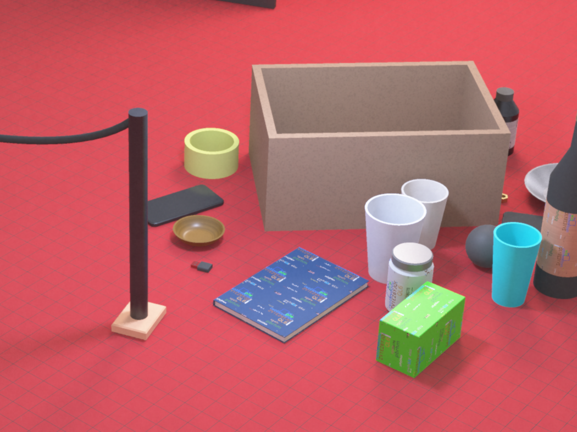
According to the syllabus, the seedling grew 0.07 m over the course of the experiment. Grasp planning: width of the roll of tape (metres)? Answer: 0.09
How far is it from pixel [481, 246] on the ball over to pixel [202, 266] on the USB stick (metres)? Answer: 0.43
